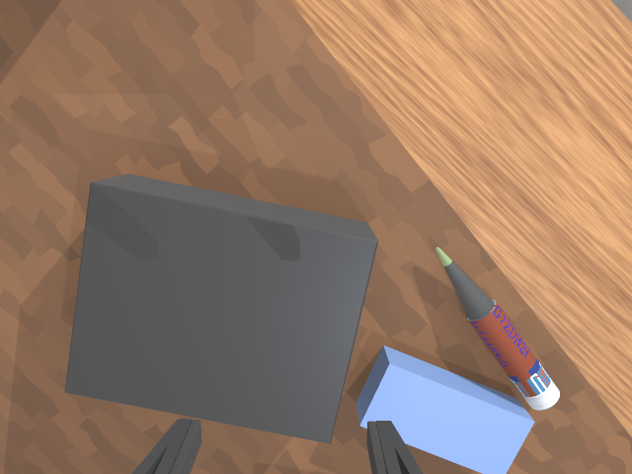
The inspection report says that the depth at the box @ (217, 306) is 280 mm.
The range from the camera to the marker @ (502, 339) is 326 mm.
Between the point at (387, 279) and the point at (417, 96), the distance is 117 mm.
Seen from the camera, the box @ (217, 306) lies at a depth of 280 mm.
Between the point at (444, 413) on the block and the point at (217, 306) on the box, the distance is 158 mm.
